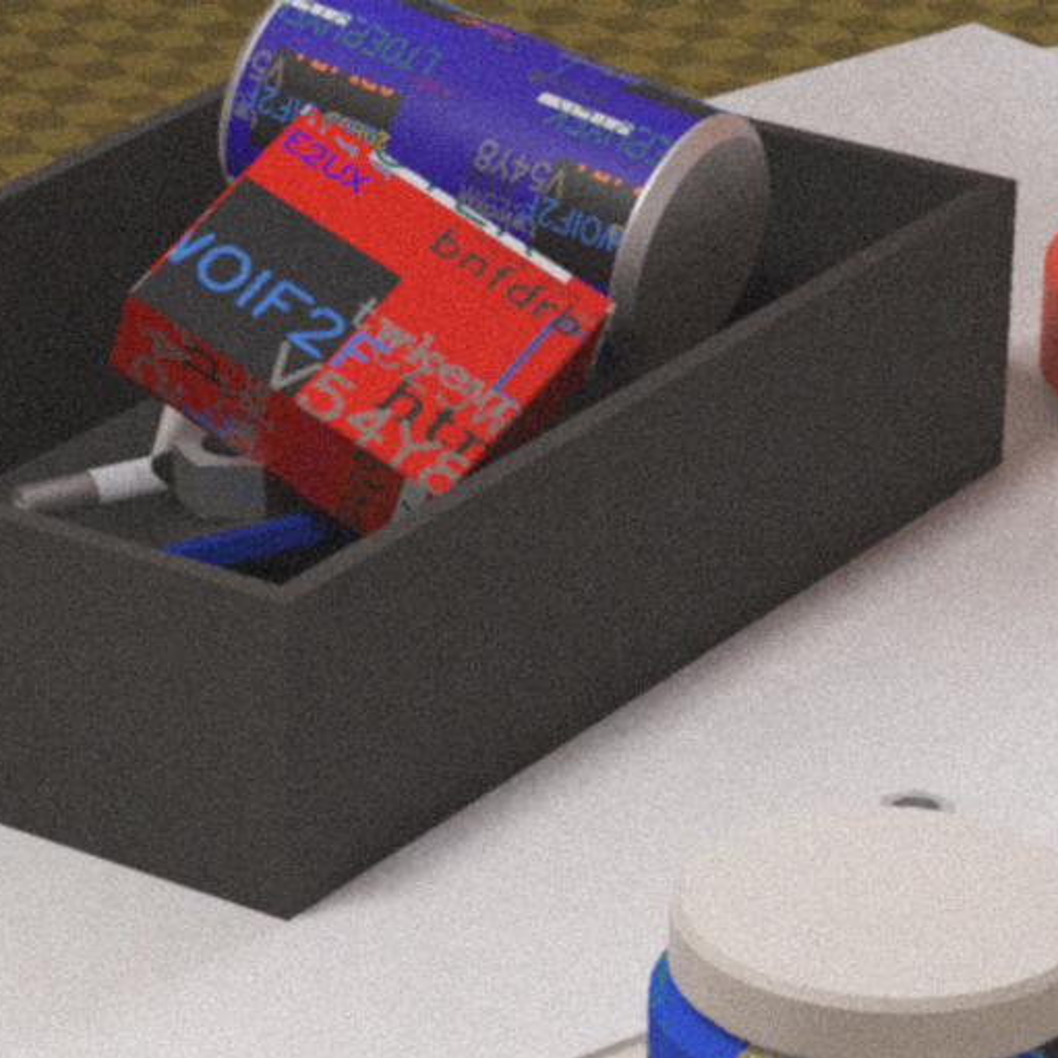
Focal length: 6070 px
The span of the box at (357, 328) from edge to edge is 0.09 m.
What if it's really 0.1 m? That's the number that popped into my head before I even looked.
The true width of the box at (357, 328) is 0.09 m.
